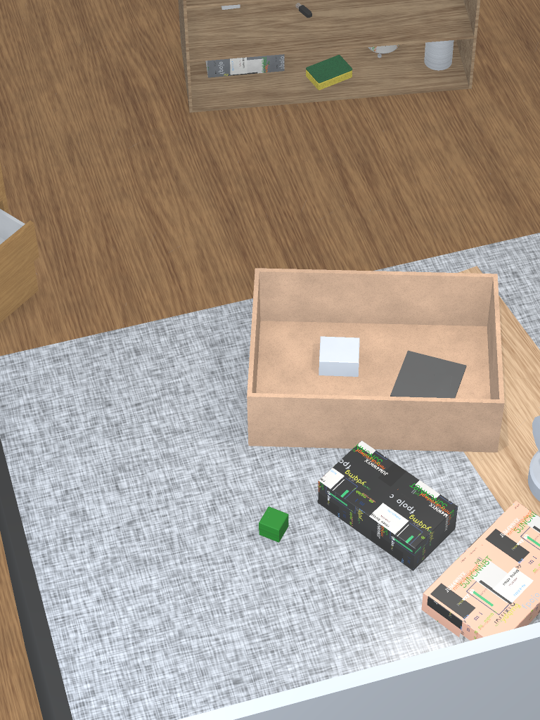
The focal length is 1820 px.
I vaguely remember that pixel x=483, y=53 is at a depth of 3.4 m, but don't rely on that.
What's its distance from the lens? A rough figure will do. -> about 4.7 m
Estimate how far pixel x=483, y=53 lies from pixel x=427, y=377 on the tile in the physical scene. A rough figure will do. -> about 2 m
